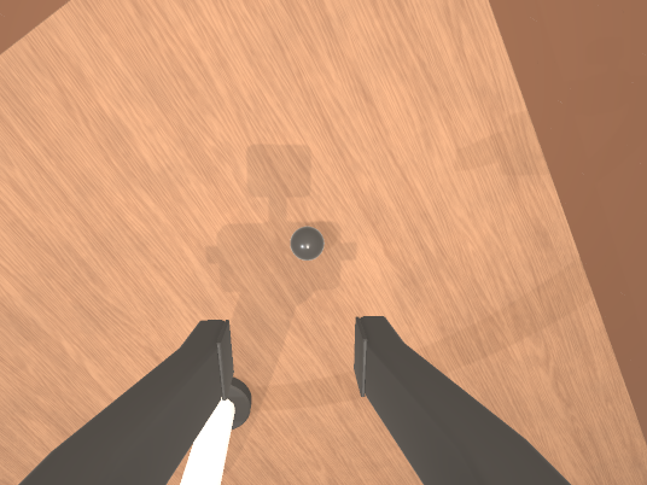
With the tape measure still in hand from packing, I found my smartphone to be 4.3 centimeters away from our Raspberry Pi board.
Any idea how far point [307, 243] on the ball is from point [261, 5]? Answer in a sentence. It's about 26.2 centimeters.
